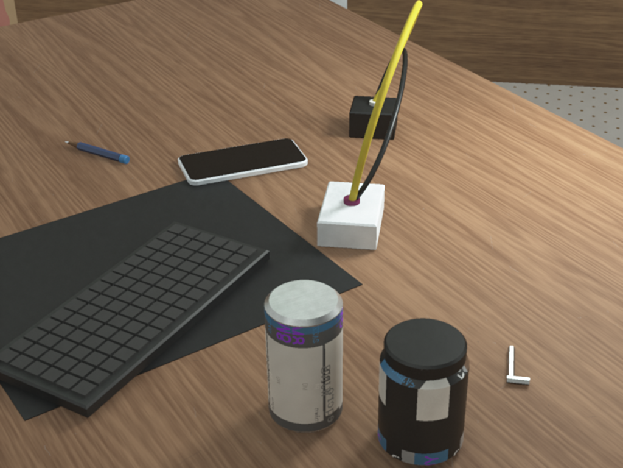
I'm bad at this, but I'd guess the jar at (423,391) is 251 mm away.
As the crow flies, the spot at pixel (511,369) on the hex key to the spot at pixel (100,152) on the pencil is 652 mm.
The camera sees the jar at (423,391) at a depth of 821 mm.
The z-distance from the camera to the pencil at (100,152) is 1360 mm.
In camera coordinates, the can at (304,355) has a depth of 856 mm.
